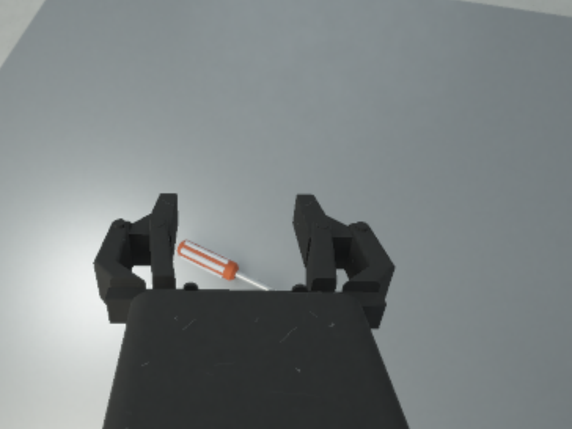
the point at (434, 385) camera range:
35.1 cm
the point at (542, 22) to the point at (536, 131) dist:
12.5 cm
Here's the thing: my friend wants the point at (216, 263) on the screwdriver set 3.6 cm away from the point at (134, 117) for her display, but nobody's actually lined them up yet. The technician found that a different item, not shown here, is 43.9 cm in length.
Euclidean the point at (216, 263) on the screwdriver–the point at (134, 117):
19.3 cm
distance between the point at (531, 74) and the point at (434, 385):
30.1 cm
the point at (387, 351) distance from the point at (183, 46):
37.2 cm
